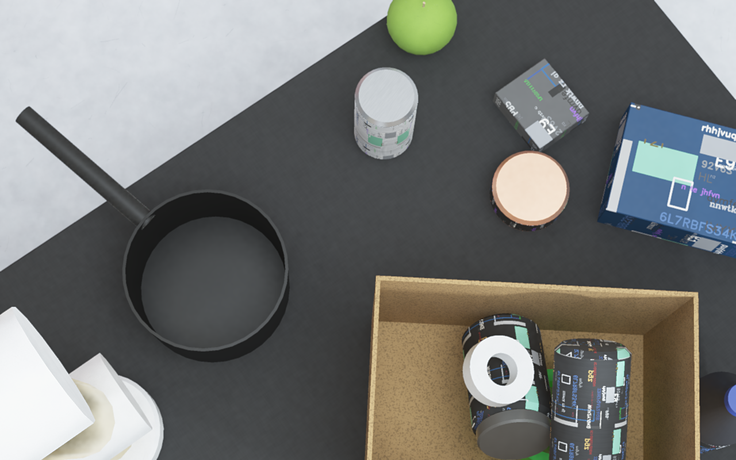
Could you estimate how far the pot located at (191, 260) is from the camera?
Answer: 1.45 m
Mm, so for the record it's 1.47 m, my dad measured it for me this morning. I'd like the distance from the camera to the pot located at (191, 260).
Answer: 1.47 m
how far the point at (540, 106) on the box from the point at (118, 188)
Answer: 0.48 m
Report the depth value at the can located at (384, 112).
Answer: 1.39 m
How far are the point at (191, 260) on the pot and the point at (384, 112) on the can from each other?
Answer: 0.28 m
